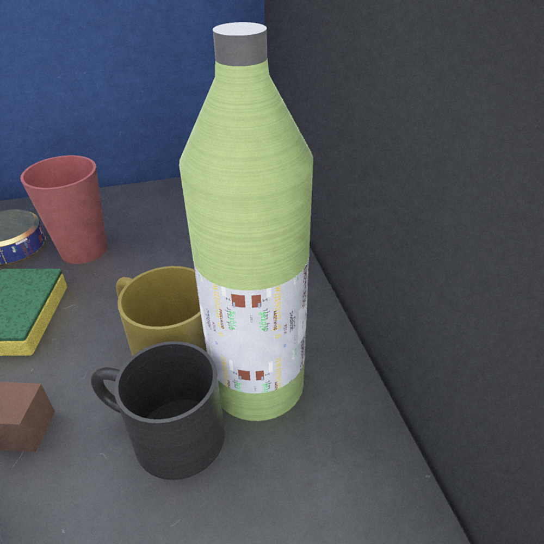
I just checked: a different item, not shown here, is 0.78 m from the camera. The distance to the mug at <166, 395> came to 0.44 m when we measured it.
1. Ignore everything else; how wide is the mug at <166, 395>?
0.074 m
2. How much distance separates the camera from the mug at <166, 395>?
0.44 m
